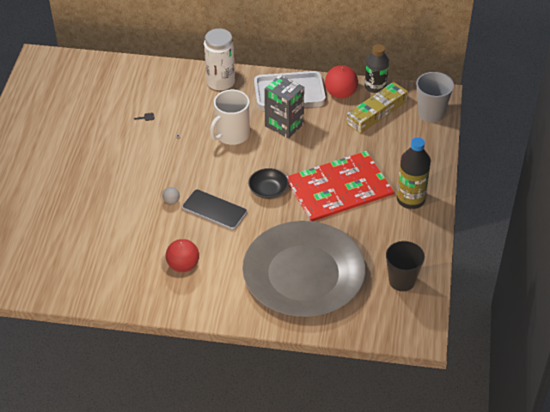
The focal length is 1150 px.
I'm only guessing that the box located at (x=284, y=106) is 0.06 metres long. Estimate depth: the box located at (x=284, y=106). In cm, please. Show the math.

Physical size ≈ 14.5 cm
Endpoints: (284, 76), (284, 136)
Apparent size = 136 − 76 = 60 px
Depth = focal length × physical size / apparent size = 1150 × 14.5 / 60 = 277.9 cm
